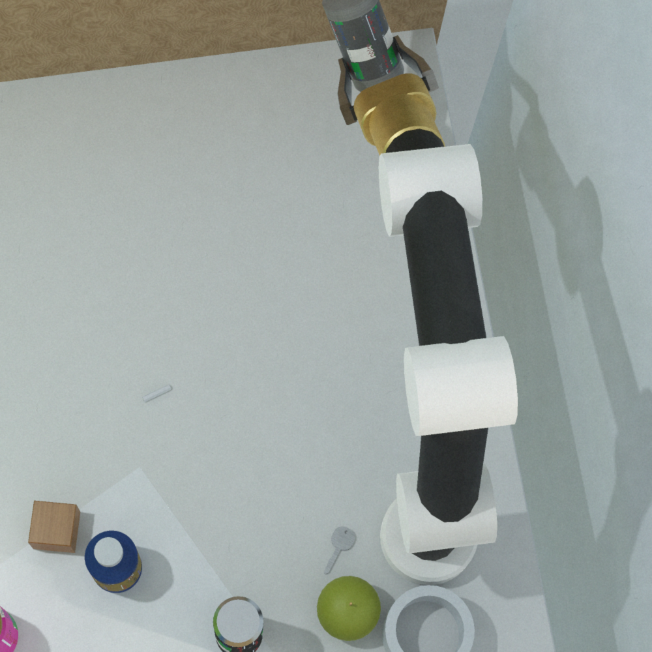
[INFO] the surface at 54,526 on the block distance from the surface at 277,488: 0.9 ft
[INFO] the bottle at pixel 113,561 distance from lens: 5.8 ft
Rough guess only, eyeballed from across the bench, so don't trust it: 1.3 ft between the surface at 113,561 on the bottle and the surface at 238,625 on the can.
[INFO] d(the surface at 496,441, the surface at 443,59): 3.9 ft
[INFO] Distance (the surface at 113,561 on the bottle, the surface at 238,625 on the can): 0.5 ft
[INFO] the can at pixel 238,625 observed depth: 5.7 ft
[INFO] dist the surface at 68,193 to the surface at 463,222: 1.9 ft
